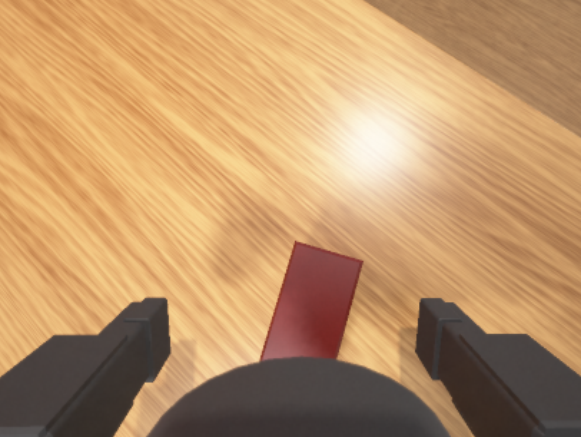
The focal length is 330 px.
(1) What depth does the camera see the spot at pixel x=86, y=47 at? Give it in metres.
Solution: 0.233
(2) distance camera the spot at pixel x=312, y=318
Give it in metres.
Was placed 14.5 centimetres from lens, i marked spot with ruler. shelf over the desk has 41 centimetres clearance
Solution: 0.145
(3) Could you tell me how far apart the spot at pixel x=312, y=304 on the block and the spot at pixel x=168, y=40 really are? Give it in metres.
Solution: 0.199
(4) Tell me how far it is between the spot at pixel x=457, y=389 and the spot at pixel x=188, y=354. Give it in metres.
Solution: 0.14
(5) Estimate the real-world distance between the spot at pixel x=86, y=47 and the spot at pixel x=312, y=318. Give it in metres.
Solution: 0.24
